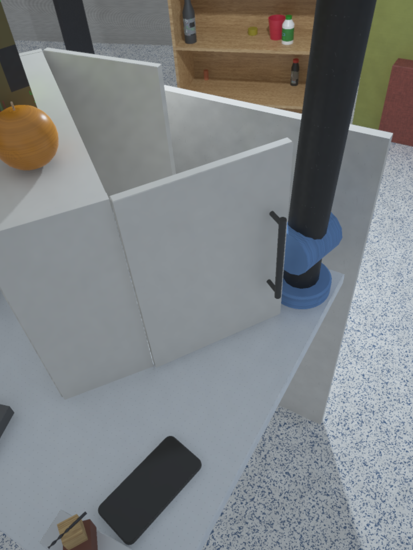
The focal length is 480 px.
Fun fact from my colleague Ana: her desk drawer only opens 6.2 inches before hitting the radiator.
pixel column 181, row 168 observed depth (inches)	43.8
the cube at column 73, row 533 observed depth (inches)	21.1
